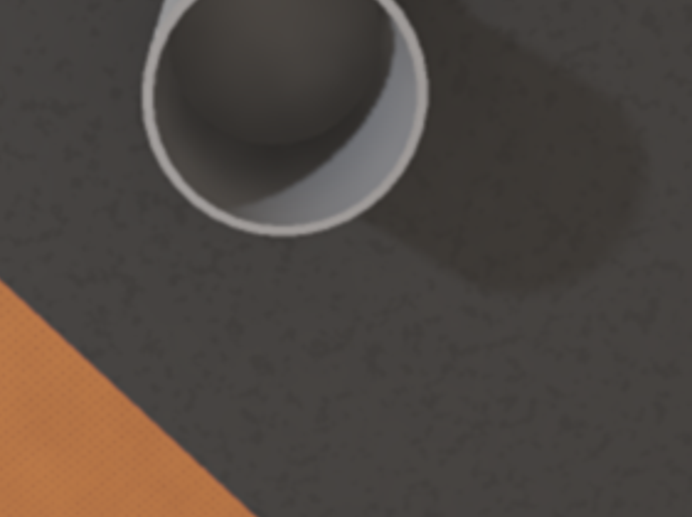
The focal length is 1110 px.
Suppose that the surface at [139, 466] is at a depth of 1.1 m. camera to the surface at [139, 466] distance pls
It's 1.1 m away.
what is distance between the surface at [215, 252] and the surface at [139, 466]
I get 0.797 m.
